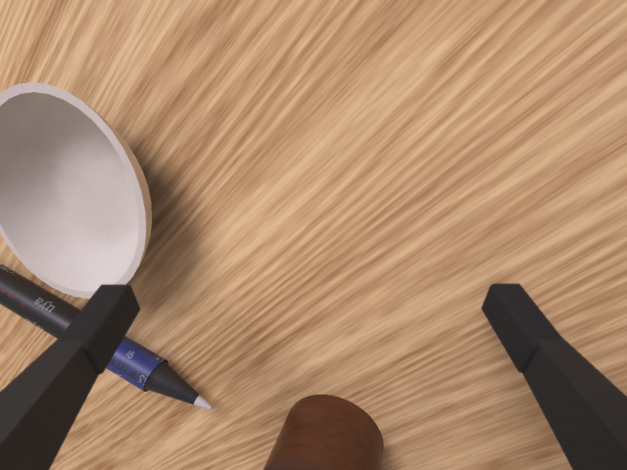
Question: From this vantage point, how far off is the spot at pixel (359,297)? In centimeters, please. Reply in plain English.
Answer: 11.6 cm, roughly.

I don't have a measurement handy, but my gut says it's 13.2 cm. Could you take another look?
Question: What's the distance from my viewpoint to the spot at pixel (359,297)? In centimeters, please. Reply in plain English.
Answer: I'd say 11.6 cm.

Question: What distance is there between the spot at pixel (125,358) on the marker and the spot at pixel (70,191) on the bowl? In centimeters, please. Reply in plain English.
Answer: The distance is about 7.6 cm.

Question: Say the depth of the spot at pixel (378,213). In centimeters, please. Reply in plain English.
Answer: Maybe 10.6 cm.

